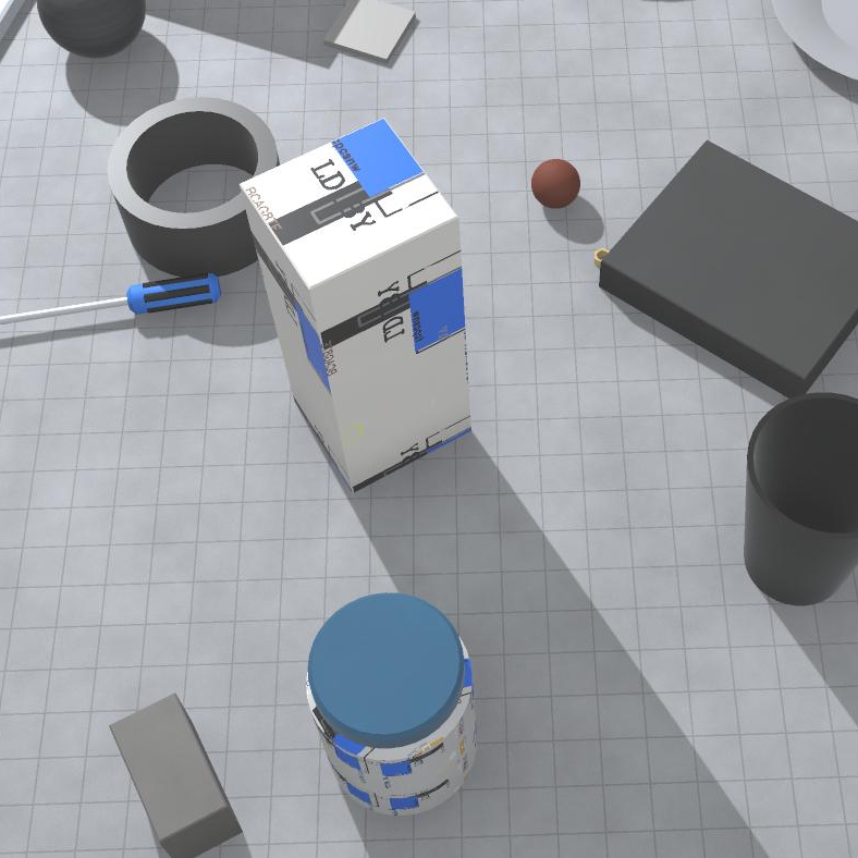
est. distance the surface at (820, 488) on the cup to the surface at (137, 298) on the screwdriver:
39.7 centimetres
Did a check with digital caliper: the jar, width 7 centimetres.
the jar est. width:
7 centimetres
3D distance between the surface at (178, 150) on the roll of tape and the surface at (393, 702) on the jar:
42.2 centimetres
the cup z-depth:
77.3 centimetres
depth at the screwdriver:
85.3 centimetres
